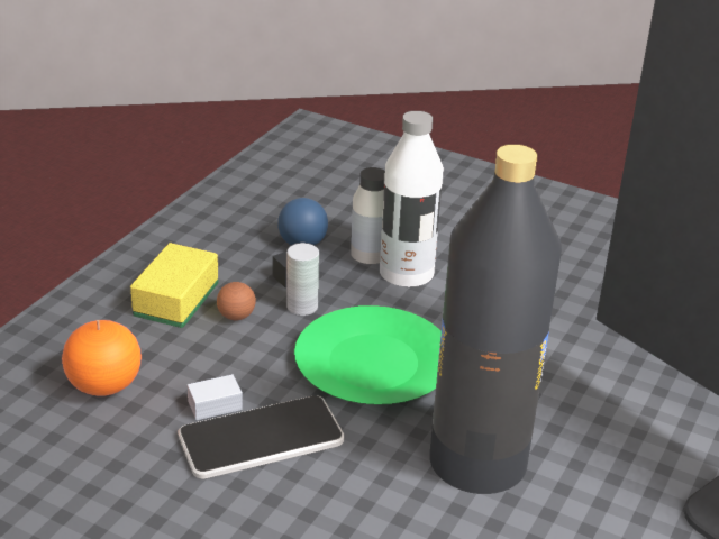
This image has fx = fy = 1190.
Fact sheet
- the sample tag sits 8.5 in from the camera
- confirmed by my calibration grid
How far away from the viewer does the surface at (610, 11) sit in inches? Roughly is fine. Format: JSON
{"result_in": 148}
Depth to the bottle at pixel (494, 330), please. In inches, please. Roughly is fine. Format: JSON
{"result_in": 37}
